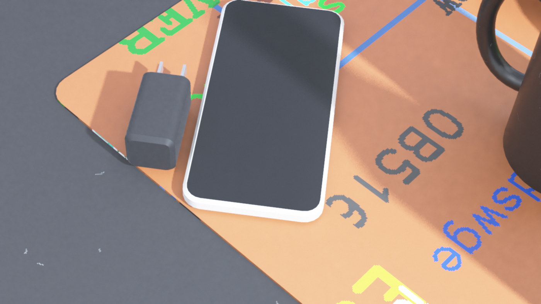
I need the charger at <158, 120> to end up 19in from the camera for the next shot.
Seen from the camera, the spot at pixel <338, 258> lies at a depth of 19in.
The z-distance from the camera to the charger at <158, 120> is 20in.
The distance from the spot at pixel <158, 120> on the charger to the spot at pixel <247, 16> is 4in.
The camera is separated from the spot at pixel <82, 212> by 20in.
